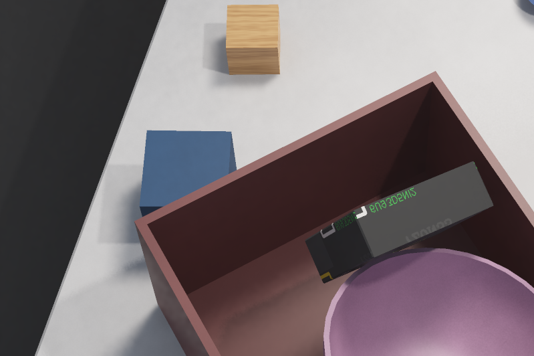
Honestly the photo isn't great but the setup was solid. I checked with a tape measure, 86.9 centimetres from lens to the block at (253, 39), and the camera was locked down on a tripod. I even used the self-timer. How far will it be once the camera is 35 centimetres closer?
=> 51.9 centimetres.
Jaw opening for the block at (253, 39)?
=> 3 centimetres.
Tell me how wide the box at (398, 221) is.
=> 2.4 centimetres.
